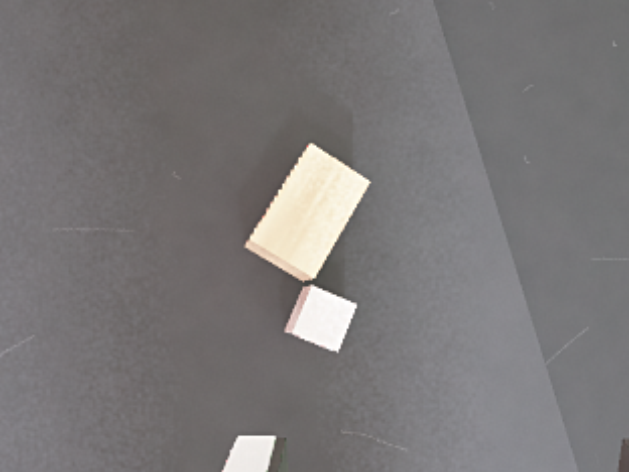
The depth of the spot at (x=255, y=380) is 24.4 centimetres.
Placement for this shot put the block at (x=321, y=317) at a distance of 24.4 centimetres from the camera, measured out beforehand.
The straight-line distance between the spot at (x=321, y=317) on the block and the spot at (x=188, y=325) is 5.5 centimetres.
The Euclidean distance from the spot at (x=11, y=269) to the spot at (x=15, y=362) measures 3.5 centimetres.
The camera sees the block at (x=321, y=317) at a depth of 24.4 centimetres.
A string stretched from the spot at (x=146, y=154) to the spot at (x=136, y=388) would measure 9.4 centimetres.
